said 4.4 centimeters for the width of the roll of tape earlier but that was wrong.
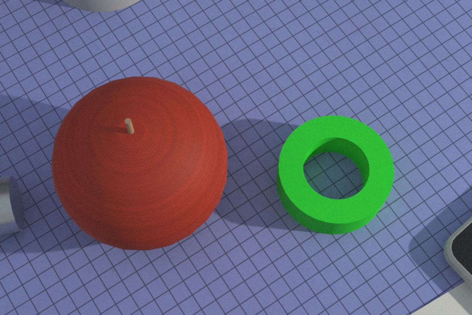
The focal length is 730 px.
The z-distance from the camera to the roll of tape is 36.1 centimeters.
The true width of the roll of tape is 5.5 centimeters.
